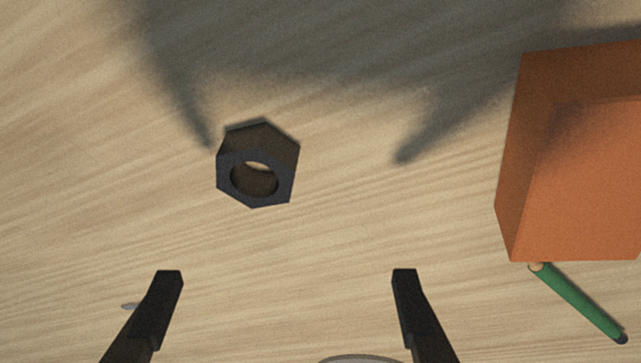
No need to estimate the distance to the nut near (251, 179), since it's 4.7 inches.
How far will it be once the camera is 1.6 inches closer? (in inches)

3.1

